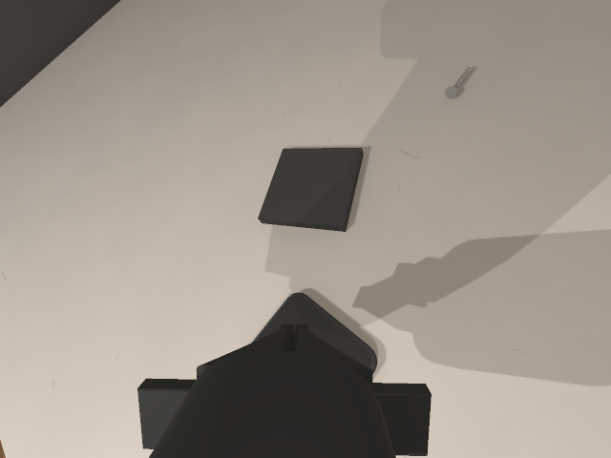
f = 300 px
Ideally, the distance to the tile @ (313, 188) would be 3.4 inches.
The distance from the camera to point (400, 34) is 11.7 inches.
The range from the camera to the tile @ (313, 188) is 9.3 inches.
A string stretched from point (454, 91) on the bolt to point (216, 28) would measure 14.2 inches.
